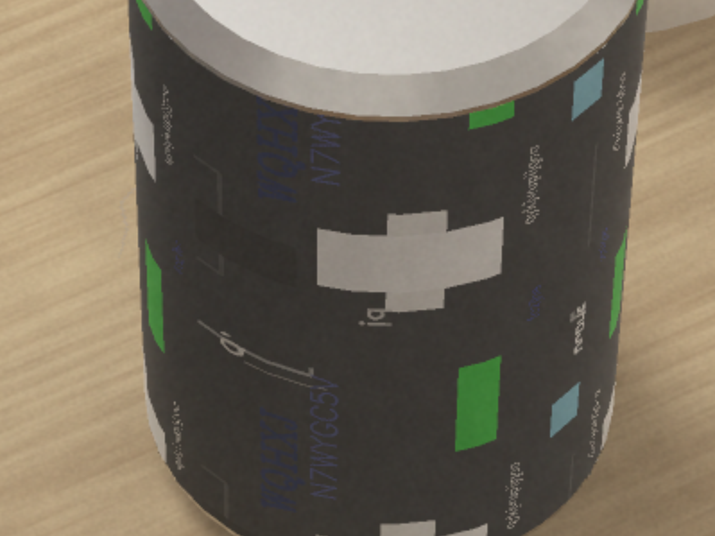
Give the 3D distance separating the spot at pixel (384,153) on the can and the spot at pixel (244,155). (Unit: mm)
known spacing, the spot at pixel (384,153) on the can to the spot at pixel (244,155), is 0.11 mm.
Roughly 21 mm. The 0.11 mm figure must have the wrong number or unit.
